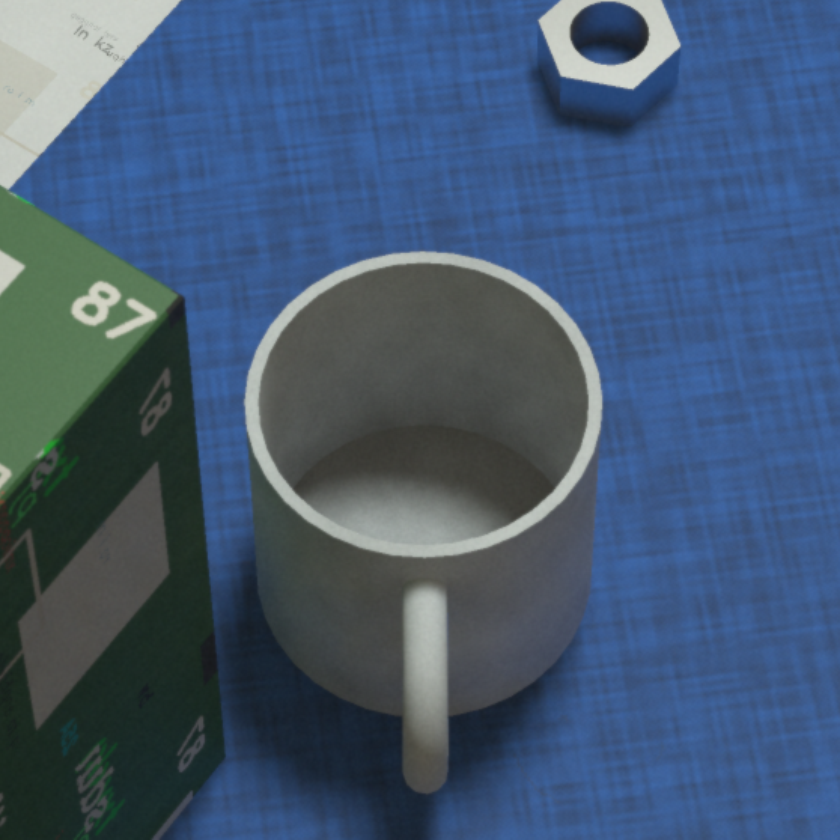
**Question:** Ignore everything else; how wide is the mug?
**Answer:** Roughly 7.7cm.

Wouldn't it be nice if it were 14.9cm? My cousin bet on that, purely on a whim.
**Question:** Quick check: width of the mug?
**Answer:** Roughly 7.7cm.

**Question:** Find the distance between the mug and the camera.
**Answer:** Roughly 99.6cm.

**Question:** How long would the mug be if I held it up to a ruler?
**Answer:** Roughly 12.3cm.

